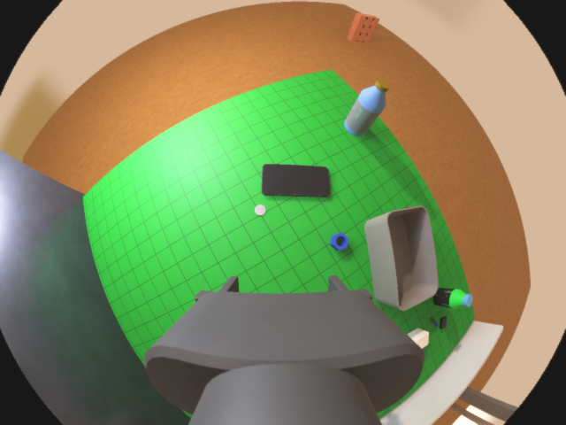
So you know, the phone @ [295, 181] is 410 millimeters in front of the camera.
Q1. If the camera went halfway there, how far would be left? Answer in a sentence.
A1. It works out to 205 millimeters.

